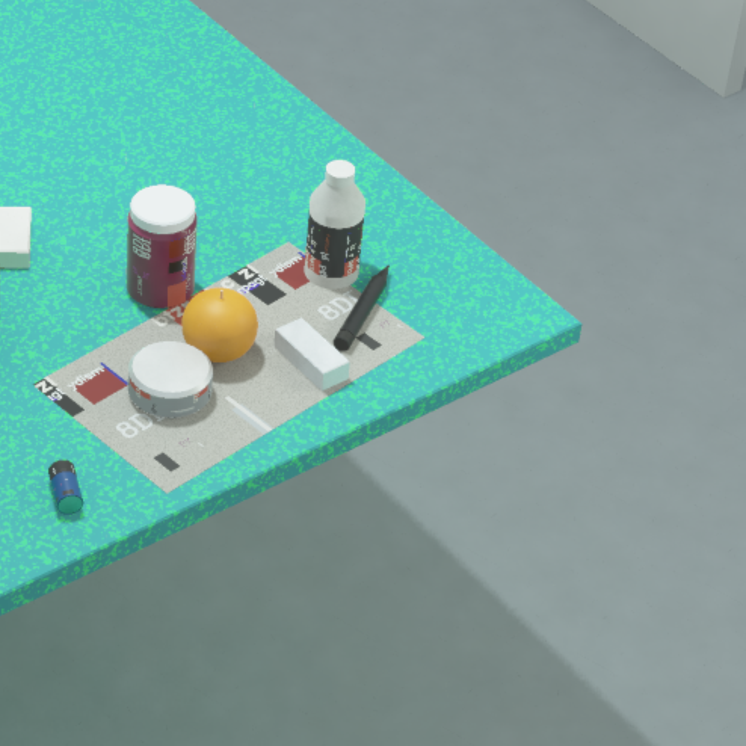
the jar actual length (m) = 0.13
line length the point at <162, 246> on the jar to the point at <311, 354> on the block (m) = 0.19
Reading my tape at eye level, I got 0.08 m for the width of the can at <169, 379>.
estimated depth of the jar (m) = 2.57
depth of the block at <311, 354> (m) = 2.54
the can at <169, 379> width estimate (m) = 0.08
